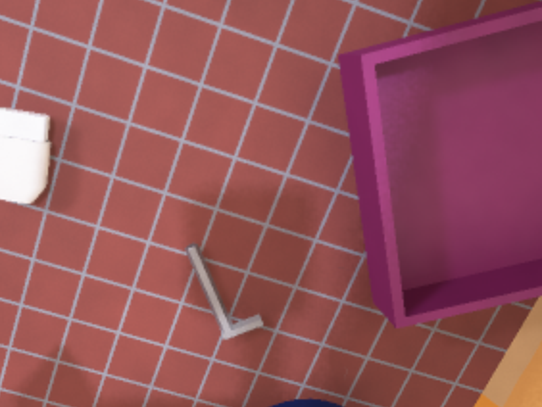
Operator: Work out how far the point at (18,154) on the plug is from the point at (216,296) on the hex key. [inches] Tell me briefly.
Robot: About 3.5 inches, straight-line.
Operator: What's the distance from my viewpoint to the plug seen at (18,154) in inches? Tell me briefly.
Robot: Close to 7.2 inches.
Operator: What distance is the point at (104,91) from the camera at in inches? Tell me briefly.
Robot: Roughly 7.7 inches from the viewpoint.
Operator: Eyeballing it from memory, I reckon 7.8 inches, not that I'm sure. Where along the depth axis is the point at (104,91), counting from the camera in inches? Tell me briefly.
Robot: Close to 7.7 inches.
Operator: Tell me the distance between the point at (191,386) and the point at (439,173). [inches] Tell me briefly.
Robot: Close to 4.8 inches.
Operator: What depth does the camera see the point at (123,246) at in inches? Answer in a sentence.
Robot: It's 8.3 inches away.
